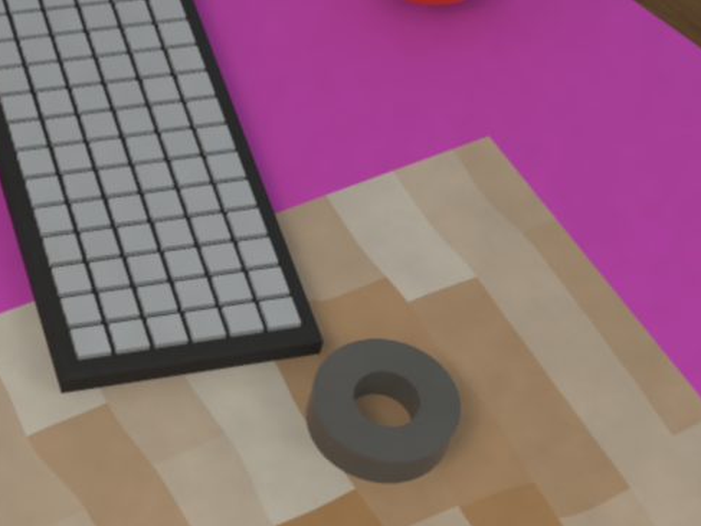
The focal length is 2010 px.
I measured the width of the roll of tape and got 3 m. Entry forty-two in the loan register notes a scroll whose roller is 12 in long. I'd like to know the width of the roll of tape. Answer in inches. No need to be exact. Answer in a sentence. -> Roughly 3 in. The 3 m figure must have the wrong number or unit.
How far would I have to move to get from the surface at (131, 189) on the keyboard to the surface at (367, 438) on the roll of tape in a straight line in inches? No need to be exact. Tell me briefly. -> Close to 7 in.
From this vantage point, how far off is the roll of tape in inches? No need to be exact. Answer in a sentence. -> I'd estimate 37 in.
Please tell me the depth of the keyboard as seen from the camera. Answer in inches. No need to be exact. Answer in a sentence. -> The depth is 40 in.
